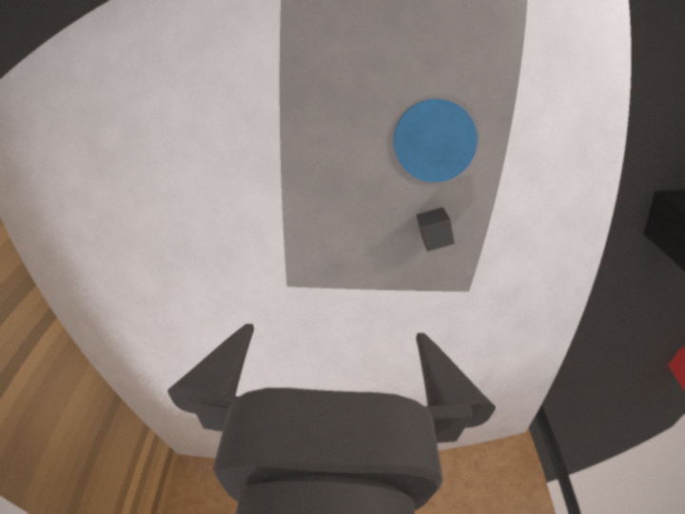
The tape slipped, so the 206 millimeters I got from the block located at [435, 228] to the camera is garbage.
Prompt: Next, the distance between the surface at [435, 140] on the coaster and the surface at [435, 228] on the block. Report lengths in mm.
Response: 99 millimeters.

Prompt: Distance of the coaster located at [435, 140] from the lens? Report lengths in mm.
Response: 343 millimeters.

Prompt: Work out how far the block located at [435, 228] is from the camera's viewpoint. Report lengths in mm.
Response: 368 millimeters.

